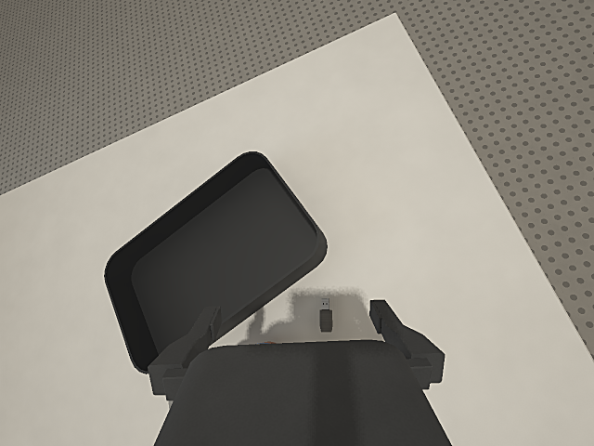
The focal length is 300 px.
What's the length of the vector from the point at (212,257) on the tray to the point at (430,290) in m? 0.26 m
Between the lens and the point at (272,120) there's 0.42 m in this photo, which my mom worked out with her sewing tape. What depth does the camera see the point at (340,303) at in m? 0.322 m
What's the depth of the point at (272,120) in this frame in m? 0.42 m
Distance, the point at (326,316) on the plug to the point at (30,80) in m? 2.471 m
